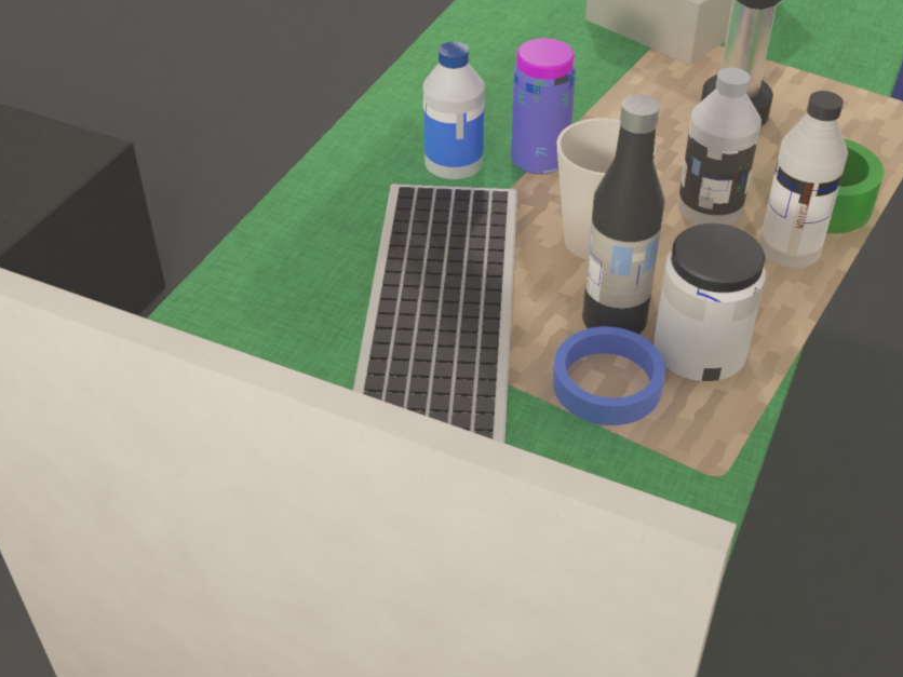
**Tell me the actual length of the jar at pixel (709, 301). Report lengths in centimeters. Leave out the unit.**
13.5

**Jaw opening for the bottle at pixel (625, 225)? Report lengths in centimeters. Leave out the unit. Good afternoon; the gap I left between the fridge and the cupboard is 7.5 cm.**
5.8

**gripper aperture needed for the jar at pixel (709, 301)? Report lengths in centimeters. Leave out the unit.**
8

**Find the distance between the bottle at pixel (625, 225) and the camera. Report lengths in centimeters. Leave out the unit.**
96.9

